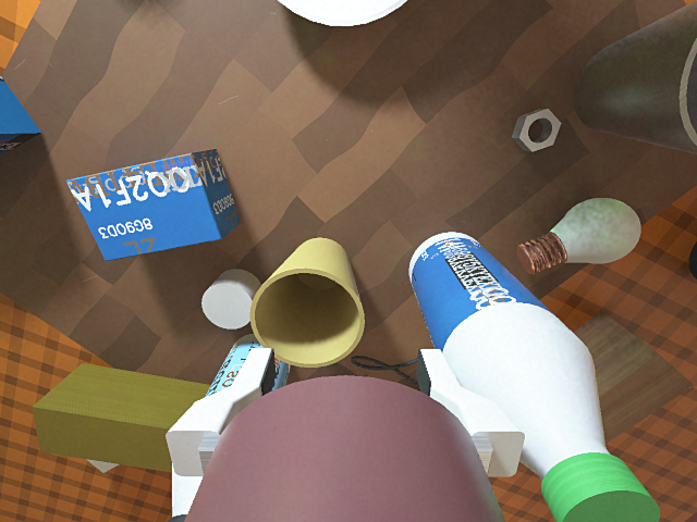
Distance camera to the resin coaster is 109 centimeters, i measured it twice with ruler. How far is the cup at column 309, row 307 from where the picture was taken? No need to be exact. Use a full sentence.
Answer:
The cup at column 309, row 307 is at a depth of 28 centimeters.
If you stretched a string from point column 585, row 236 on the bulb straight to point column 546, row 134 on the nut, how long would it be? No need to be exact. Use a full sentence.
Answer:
From point column 585, row 236 on the bulb to point column 546, row 134 on the nut it is 8 centimeters.
